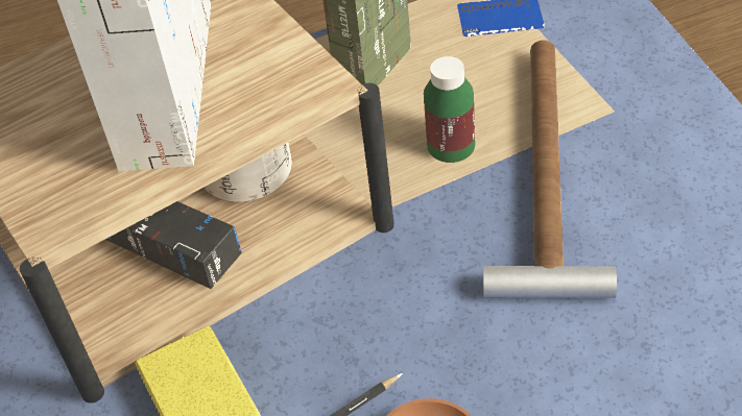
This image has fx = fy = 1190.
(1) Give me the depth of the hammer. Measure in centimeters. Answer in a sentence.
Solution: The camera is 103.6 centimeters from the hammer.
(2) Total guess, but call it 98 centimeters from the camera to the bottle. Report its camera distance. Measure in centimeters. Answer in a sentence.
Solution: It's roughly 106.4 centimeters from the lens.
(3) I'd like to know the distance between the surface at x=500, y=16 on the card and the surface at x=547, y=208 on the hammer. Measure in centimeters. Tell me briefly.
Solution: roughly 29.3 centimeters
